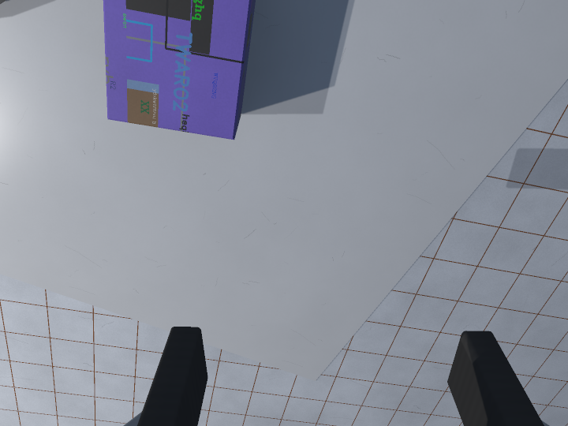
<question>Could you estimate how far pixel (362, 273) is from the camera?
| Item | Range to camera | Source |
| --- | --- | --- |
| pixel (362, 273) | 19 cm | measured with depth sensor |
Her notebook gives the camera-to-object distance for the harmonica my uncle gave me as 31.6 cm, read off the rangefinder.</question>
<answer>19 cm</answer>
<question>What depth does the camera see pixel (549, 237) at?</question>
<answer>around 18.2 cm</answer>
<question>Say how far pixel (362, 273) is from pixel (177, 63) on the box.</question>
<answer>around 12.2 cm</answer>
